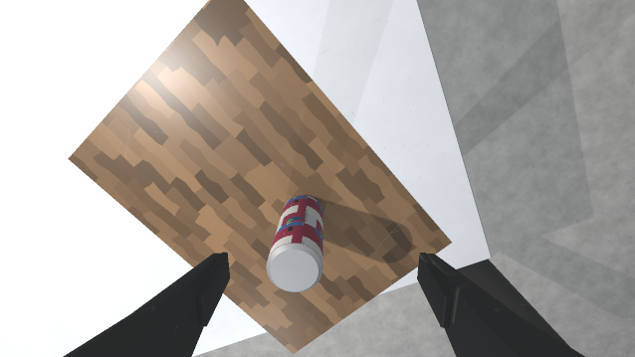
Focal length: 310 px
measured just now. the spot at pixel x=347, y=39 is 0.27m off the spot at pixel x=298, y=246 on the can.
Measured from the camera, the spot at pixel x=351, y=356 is 1.73m away.
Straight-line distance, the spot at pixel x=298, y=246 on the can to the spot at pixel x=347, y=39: 0.27m.
